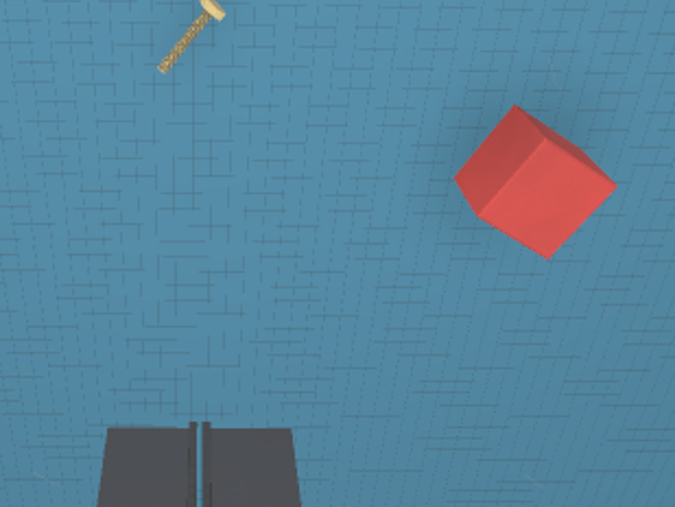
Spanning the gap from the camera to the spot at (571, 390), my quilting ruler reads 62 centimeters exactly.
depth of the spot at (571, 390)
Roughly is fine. 62 centimeters
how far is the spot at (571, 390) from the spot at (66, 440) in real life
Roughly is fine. 38 centimeters
